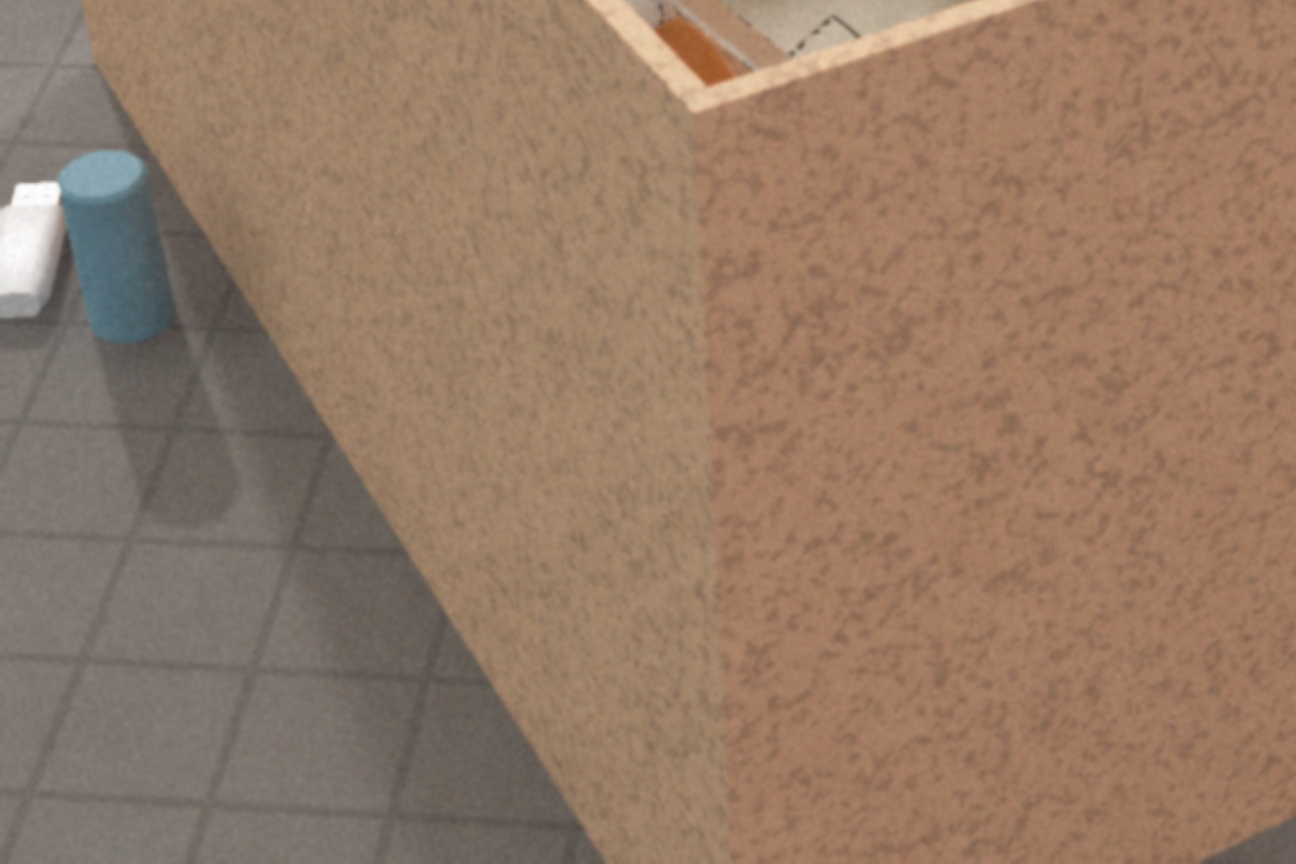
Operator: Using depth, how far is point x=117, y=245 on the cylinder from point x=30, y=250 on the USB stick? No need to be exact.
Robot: 0.05 metres.
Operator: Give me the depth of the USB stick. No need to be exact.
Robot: 0.7 metres.
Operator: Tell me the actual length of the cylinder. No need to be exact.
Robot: 0.05 metres.
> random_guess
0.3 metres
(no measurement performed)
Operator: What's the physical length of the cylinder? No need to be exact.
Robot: 0.05 metres.
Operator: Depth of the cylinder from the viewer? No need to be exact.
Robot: 0.67 metres.
